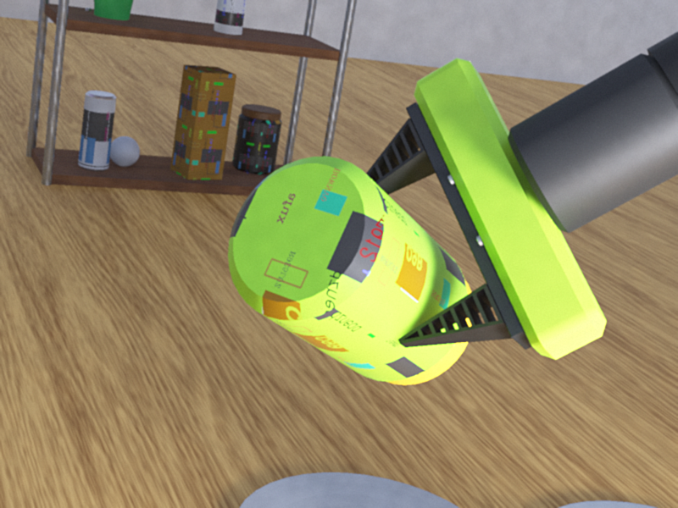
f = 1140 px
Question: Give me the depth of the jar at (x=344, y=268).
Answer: 45.7 cm

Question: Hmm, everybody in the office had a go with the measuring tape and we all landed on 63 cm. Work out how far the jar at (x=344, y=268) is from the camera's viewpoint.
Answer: 63 cm

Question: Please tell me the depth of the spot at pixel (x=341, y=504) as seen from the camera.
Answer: 145.2 cm

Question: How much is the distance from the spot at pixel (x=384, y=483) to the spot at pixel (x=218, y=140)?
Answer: 151.4 cm

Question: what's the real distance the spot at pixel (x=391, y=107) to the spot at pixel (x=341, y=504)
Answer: 328.5 cm

